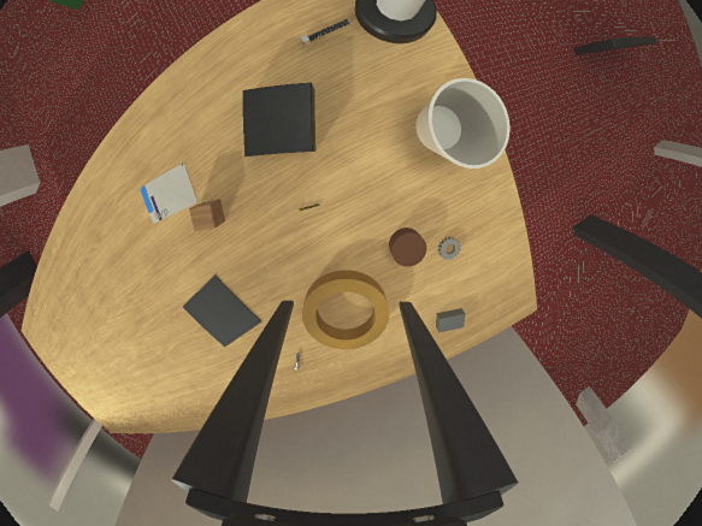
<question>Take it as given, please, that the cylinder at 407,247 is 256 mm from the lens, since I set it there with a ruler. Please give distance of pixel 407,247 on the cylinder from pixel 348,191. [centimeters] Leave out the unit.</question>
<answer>7.9</answer>
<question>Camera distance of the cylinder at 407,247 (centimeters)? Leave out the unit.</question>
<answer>25.6</answer>
